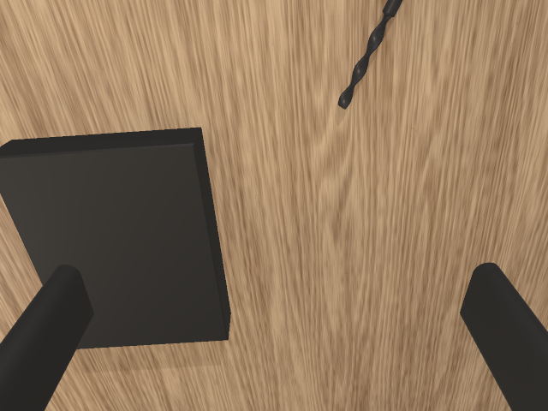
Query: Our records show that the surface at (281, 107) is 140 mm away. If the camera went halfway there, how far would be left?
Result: 70 mm.
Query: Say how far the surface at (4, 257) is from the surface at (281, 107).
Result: 136 mm.
